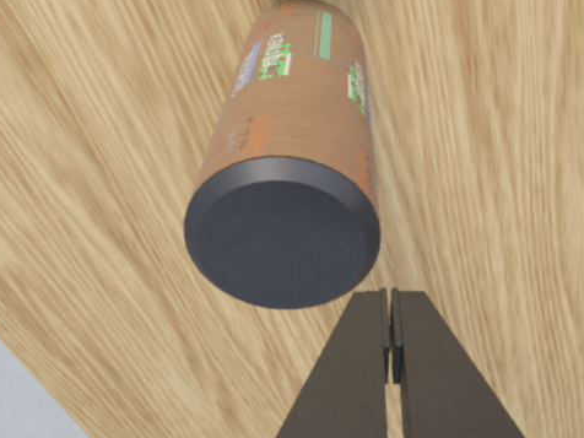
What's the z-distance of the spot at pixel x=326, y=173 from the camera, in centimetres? Around 14.7 centimetres.
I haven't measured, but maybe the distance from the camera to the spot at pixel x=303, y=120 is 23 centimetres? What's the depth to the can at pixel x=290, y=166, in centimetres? Around 14.5 centimetres.
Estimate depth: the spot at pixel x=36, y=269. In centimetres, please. Around 35.5 centimetres.
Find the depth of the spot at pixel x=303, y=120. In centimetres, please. Around 16.1 centimetres.
